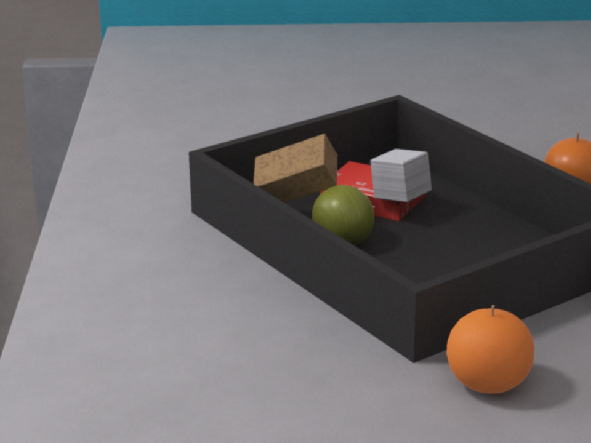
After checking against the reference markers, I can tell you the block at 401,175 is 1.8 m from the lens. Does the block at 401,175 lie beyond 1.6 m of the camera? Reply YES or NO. YES
